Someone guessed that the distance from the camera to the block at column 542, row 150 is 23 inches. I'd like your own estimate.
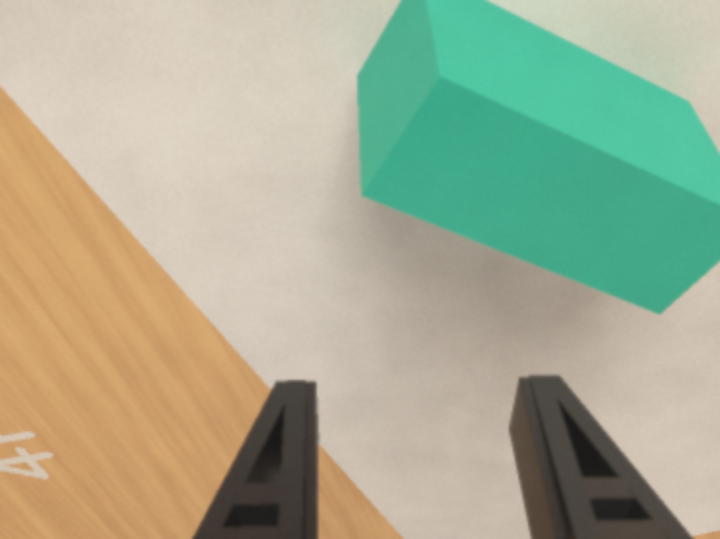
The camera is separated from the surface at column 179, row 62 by 6.1 inches.
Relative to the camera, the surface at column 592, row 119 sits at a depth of 5.2 inches.
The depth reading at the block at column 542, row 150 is 4.9 inches.
